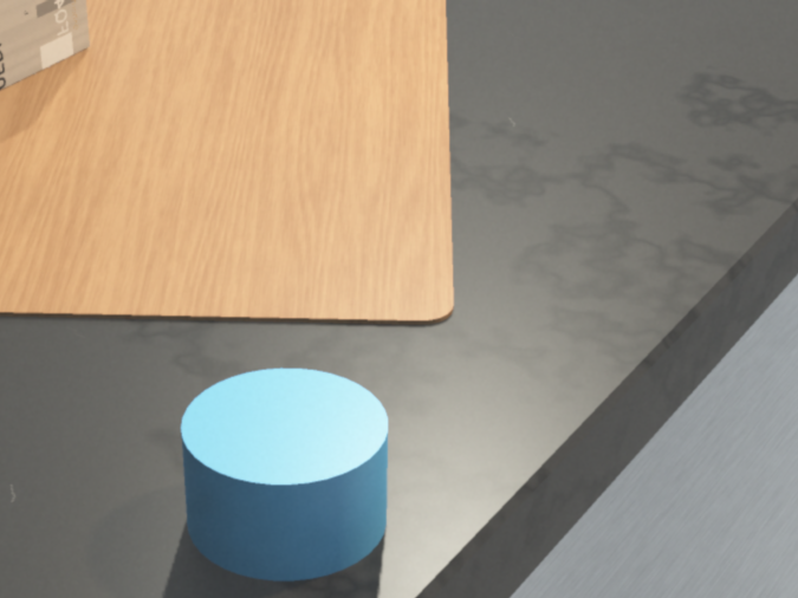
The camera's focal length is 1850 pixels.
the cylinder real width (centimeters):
4
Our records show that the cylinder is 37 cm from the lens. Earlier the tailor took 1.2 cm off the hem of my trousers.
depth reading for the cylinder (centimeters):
37
